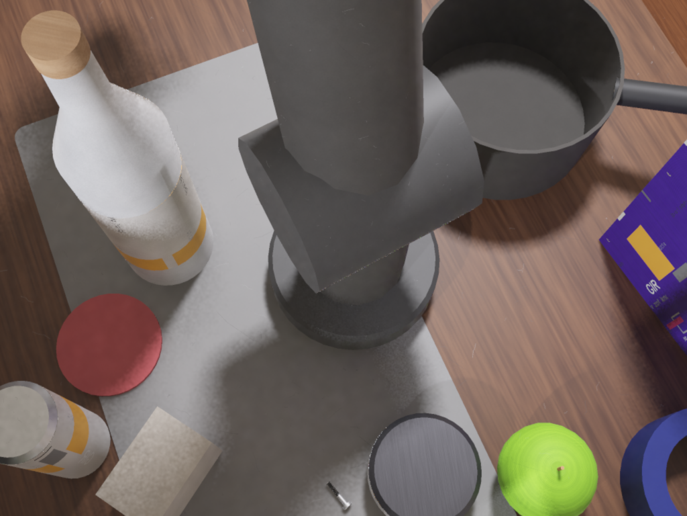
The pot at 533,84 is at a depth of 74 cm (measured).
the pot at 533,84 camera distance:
74 cm
